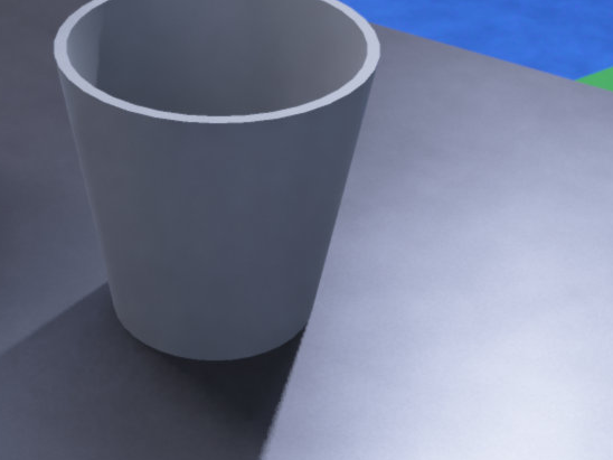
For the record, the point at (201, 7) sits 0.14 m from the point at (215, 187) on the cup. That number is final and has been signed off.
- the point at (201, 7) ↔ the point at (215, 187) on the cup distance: 0.14 m
